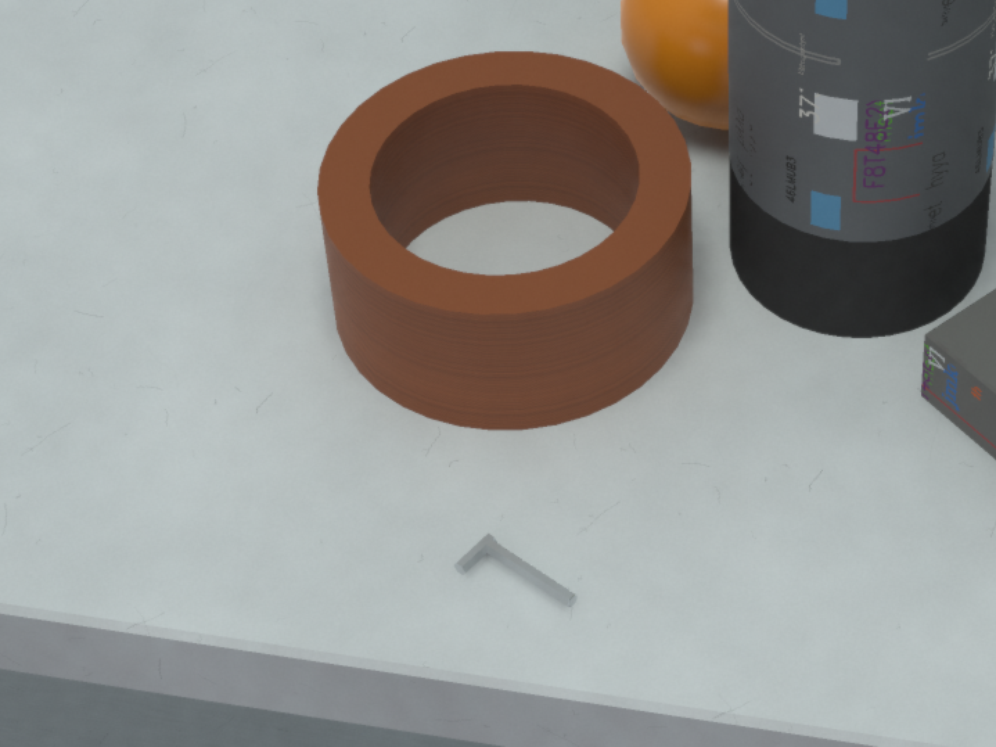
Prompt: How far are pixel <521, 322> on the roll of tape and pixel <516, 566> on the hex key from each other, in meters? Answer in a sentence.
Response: They're about 0.065 m apart.

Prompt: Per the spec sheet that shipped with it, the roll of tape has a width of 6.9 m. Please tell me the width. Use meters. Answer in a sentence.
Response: 6.9 m can't be right. It looks like about 0.101 m.

